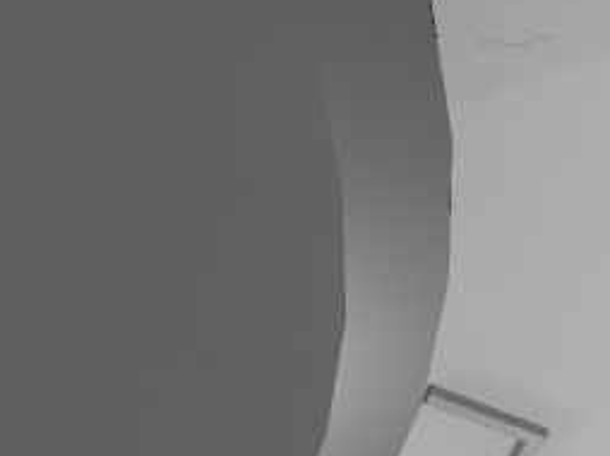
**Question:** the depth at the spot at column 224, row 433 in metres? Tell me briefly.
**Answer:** Maybe 0.034 meters.

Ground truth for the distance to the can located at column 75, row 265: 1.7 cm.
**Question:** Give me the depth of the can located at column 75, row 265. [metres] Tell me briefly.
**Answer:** No need to estimate: it's 0.017 meters.

